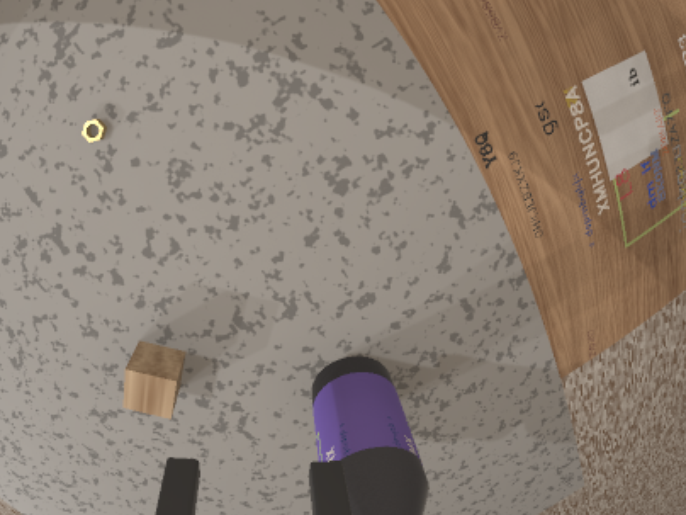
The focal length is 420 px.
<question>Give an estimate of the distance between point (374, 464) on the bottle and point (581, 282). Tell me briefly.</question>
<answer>Close to 0.17 m.</answer>
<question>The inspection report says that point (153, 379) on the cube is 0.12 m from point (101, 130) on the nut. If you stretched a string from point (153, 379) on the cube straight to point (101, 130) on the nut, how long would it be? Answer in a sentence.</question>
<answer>I get 0.12 m.</answer>
